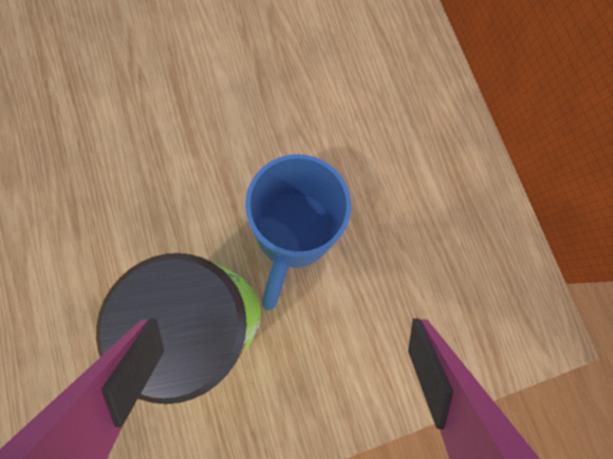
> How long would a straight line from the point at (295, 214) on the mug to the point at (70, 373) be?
21.5 centimeters
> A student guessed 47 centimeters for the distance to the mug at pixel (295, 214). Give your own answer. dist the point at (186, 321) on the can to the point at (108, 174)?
19.1 centimeters
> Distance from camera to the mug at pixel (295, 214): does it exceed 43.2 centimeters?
no
